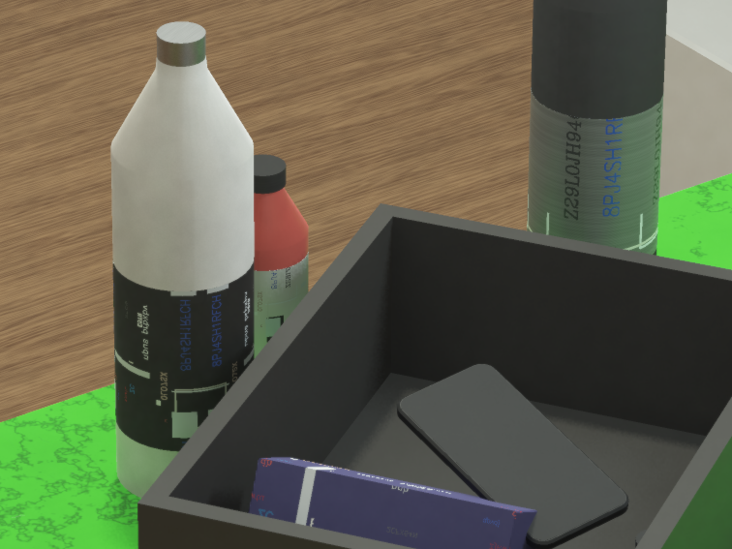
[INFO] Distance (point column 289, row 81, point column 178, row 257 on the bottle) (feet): 6.5
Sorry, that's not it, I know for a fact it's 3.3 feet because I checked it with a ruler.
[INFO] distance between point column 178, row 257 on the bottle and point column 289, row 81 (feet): 3.3
